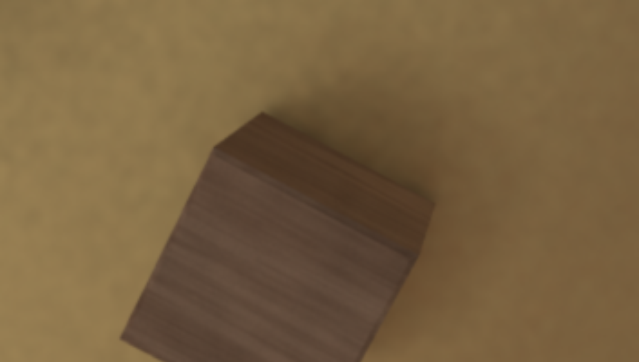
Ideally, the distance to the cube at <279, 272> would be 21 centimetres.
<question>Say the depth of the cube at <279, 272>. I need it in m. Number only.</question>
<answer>0.246</answer>
